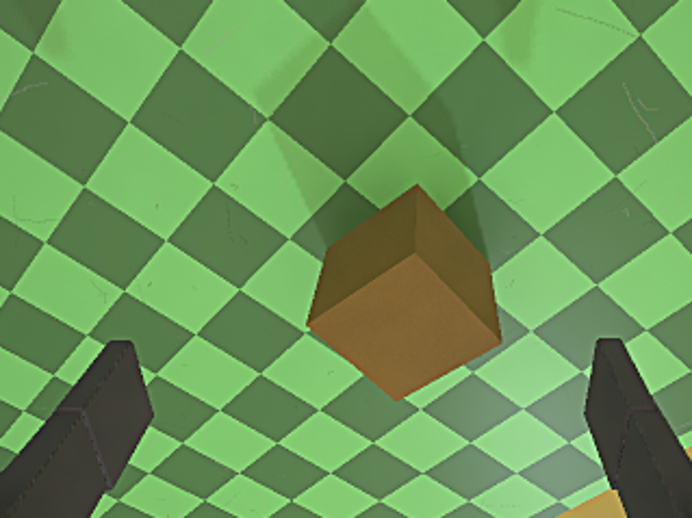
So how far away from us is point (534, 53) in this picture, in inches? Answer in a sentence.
Point (534, 53) sits about 5.5 inches away.
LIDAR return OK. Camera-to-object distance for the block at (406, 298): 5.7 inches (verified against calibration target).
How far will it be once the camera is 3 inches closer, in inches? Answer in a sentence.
That comes to 2.7 inches.
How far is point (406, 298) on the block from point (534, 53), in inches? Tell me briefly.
Straight line: 2.8 inches.
